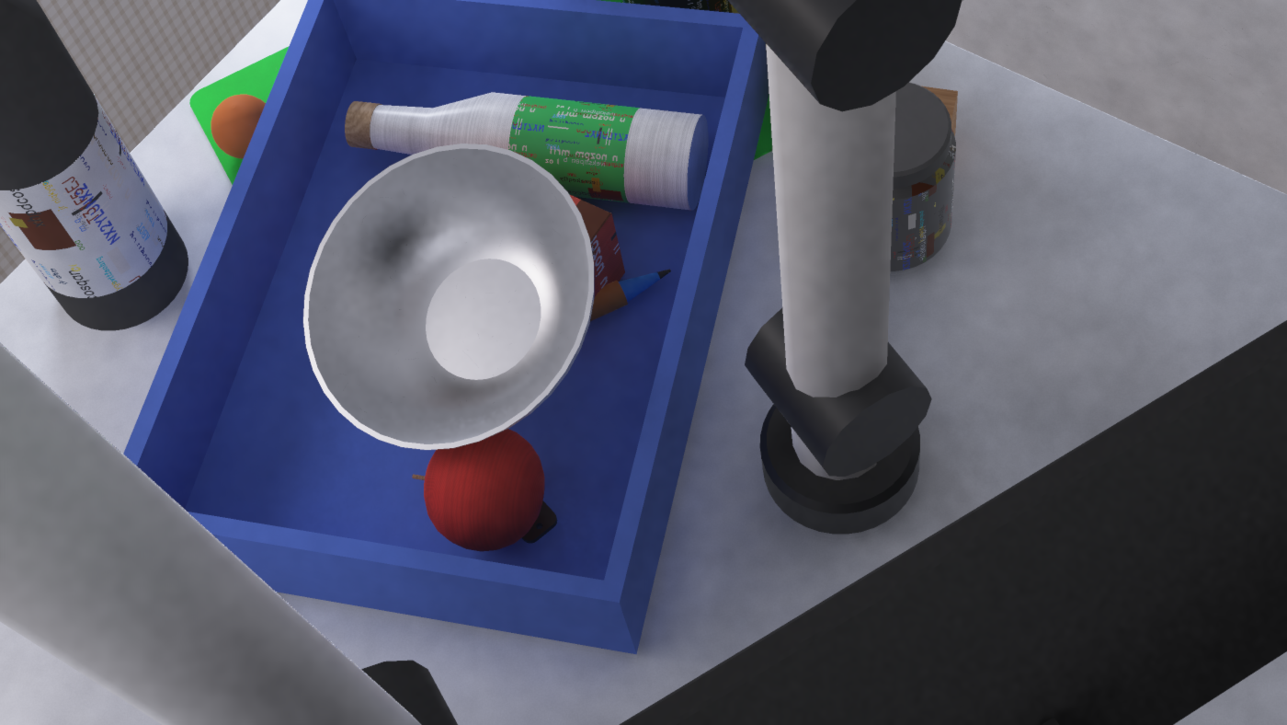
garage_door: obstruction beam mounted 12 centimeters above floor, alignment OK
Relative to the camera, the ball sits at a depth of 115.8 centimeters.
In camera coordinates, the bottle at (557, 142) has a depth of 109.4 centimeters.
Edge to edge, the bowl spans 16.9 centimeters.
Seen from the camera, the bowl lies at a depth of 103.4 centimeters.
